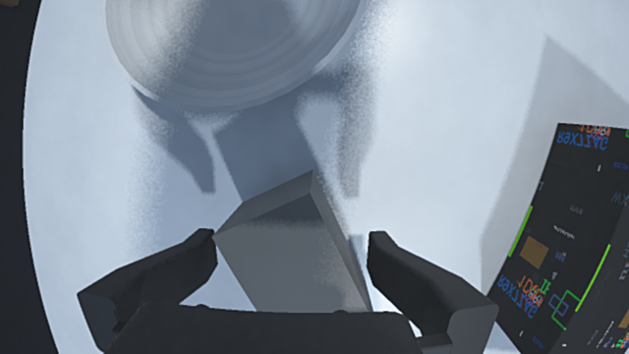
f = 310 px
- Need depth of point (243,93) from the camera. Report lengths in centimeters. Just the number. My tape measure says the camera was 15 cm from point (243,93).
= 15
